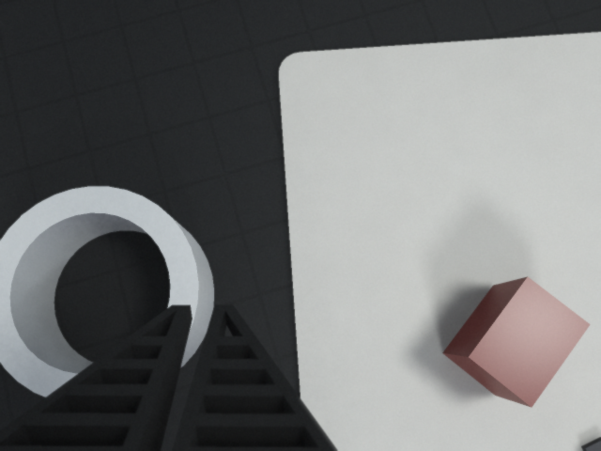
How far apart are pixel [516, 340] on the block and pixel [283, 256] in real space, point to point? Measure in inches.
5.1 inches
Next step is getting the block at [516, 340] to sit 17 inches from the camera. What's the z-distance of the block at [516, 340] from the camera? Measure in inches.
10.1 inches
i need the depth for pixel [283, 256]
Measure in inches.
12.5 inches
